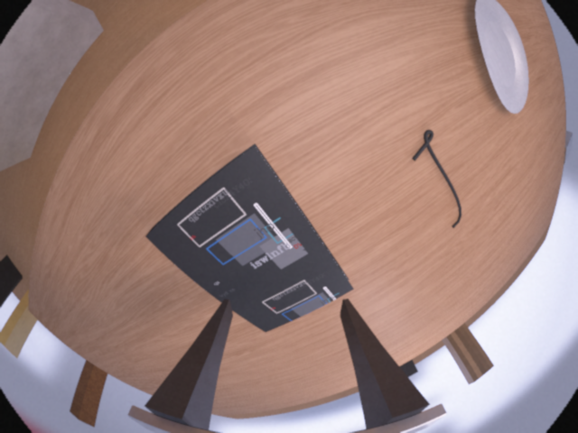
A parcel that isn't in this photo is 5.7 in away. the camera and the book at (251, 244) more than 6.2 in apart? yes
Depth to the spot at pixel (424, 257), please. about 10.4 in
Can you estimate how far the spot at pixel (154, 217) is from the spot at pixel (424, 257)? about 13.9 in
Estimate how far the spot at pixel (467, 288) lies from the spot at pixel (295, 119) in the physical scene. about 21.4 in
